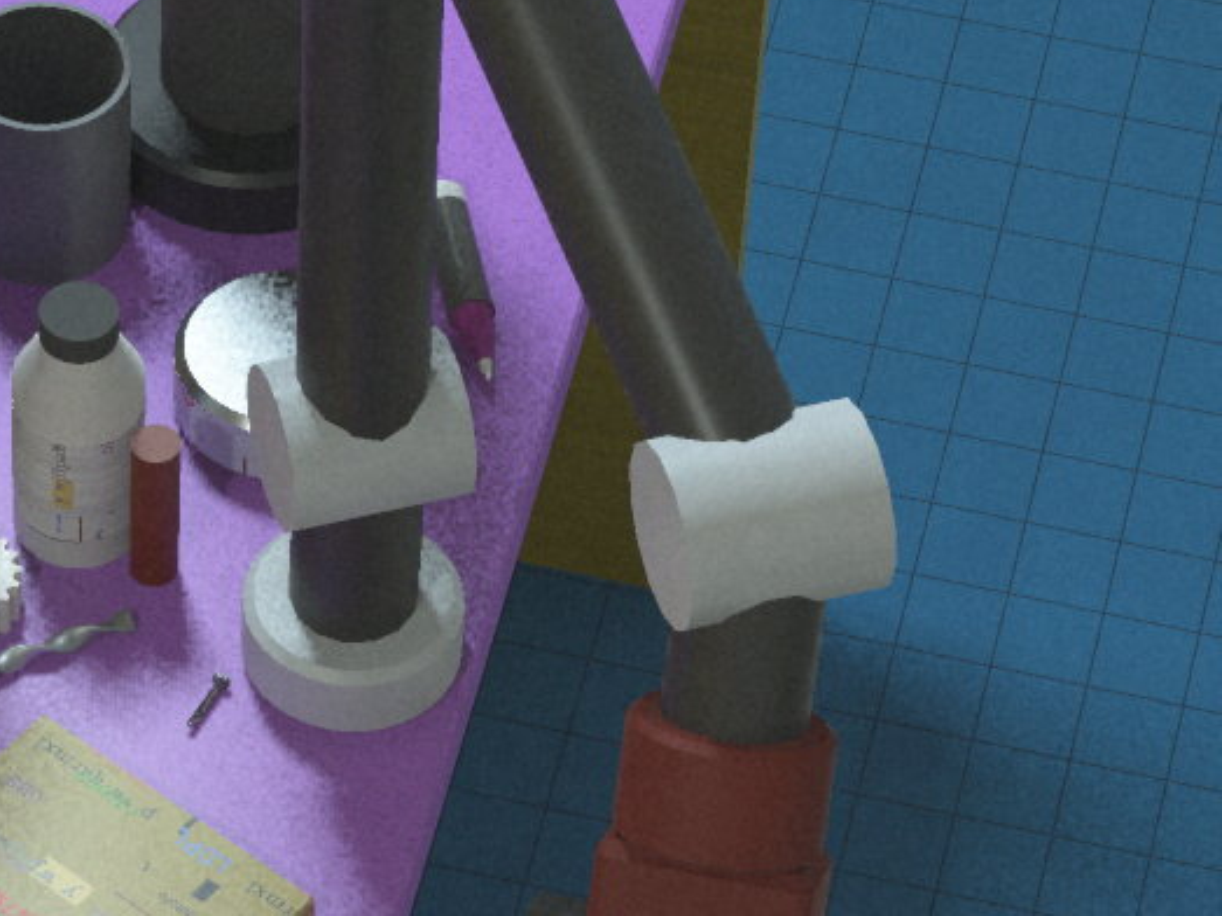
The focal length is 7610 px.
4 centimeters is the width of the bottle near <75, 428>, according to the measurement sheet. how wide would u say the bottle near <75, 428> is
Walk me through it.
True size = 4.0 cm (as stated)
There's nothing to calculate: the width is 4.0 cm.
